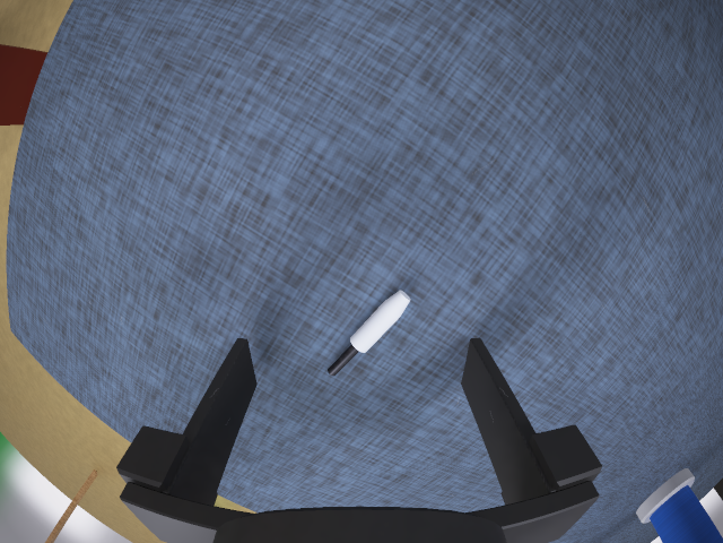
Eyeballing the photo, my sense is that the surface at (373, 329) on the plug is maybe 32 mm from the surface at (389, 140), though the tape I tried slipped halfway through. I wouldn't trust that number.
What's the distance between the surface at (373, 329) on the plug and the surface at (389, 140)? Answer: In the real scene, the surface at (373, 329) on the plug and the surface at (389, 140) are separated by 66 mm, point to point.
